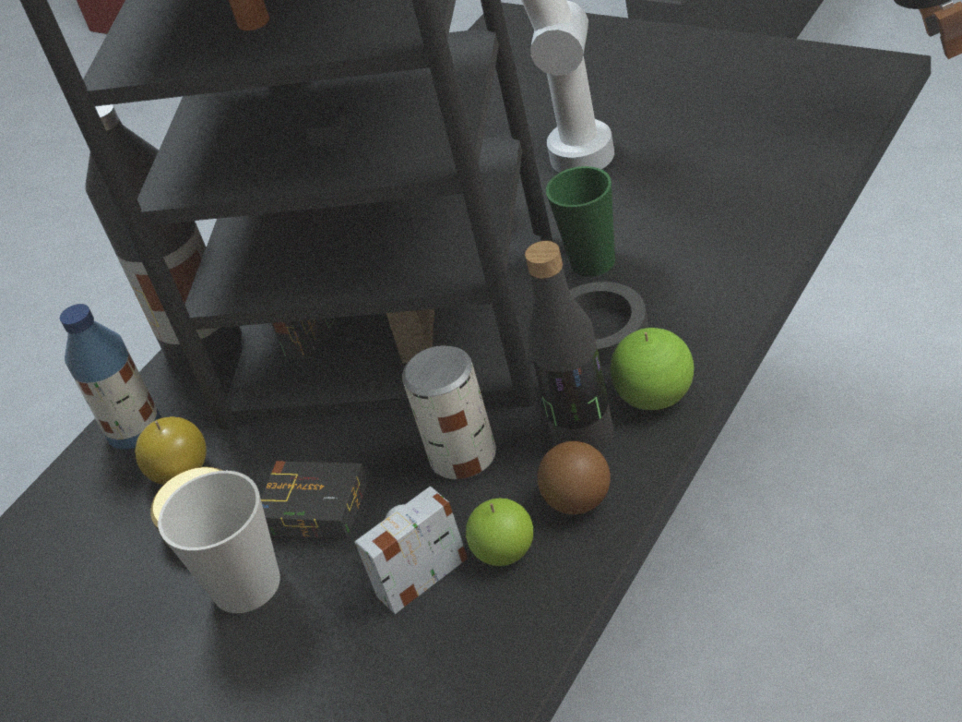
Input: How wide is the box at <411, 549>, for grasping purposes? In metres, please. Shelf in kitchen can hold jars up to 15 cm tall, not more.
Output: 0.09
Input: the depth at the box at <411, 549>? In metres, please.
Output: 1.27
